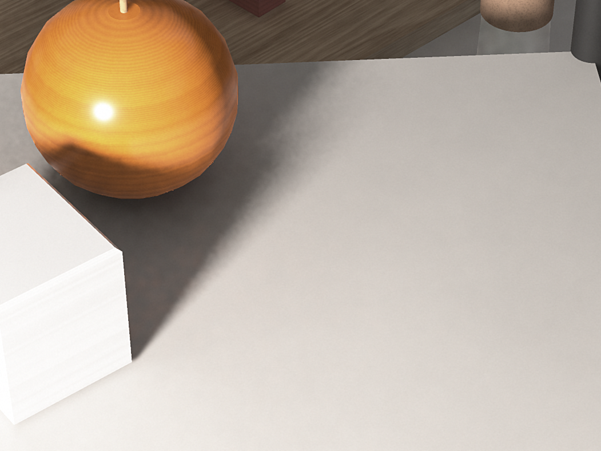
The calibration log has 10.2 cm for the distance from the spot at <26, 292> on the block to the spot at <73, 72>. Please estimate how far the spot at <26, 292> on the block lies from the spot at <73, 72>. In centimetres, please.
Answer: 10.2 cm
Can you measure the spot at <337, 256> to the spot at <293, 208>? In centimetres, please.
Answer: 3.1 cm
